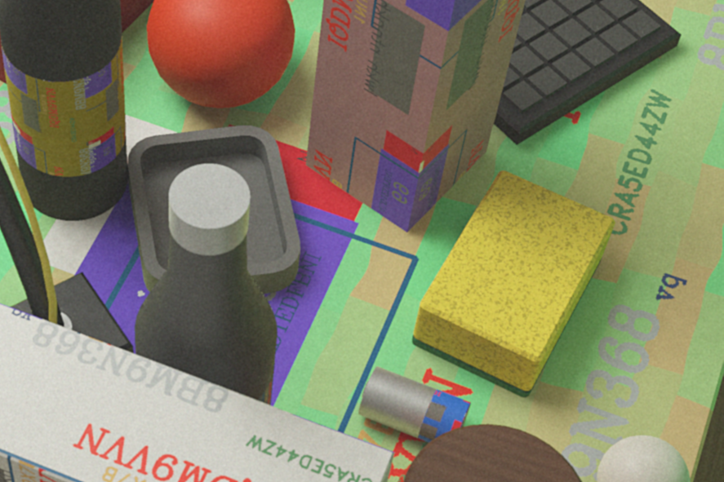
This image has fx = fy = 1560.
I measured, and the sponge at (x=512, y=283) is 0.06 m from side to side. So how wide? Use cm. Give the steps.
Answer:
Real size ≈ 6.0 cm (your figure)
So the width is 6.0 cm.
